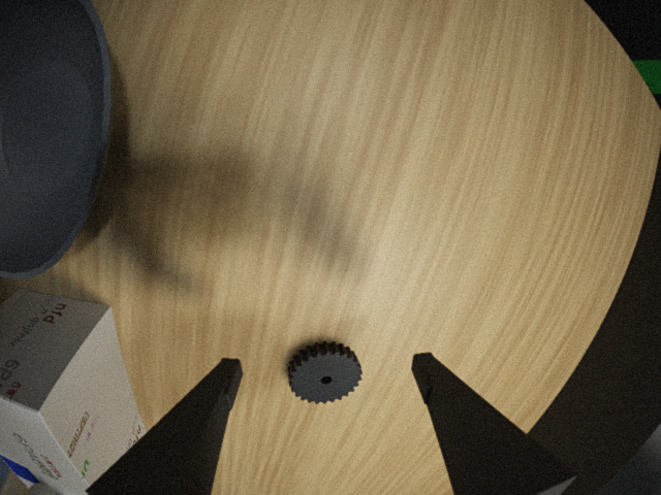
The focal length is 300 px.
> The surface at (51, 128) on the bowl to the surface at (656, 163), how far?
52.3 centimeters
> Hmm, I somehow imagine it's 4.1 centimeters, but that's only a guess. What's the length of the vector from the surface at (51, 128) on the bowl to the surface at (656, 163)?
52.3 centimeters
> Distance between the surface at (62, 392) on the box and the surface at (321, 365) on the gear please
13.6 centimeters
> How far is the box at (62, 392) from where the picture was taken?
8.2 centimeters
